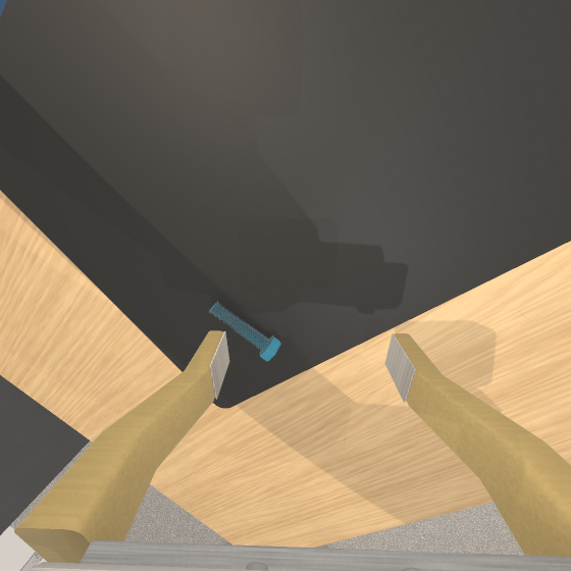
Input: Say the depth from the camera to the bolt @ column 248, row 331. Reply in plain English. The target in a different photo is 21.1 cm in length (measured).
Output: 18.9 cm or so.
